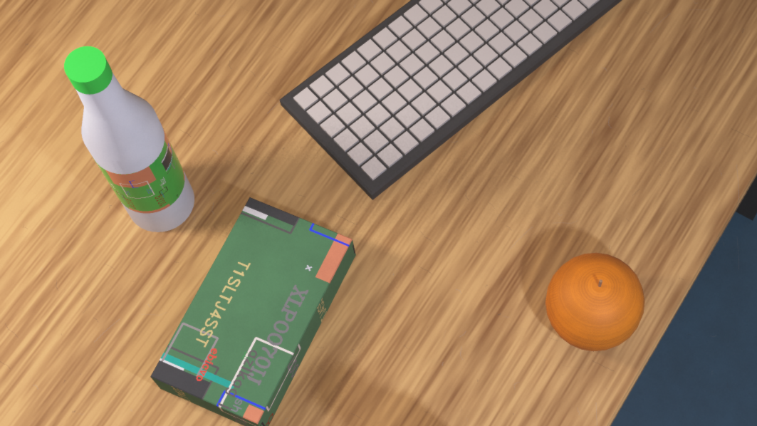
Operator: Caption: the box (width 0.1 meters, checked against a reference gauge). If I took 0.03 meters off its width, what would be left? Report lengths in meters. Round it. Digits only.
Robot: 0.07
